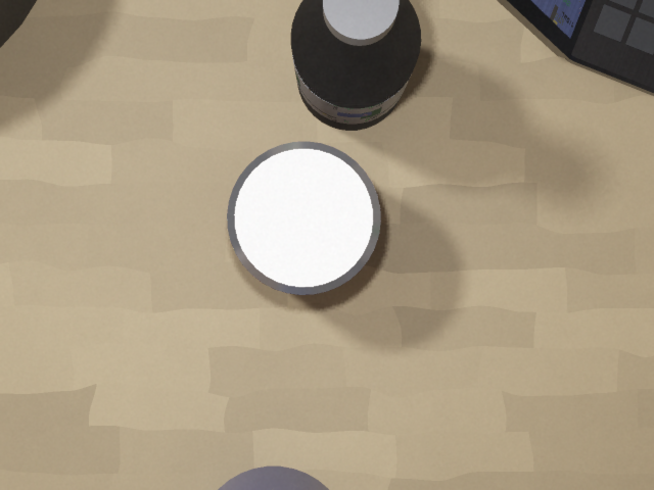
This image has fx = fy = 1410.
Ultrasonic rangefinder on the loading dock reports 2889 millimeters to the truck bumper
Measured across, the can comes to 73 millimeters.
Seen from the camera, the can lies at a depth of 675 millimeters.
